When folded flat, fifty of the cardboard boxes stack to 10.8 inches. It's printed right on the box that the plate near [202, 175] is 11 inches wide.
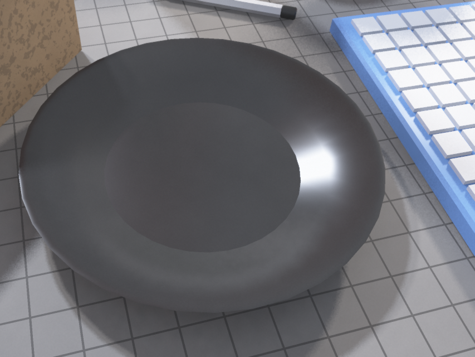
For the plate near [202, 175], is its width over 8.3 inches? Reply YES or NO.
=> YES.
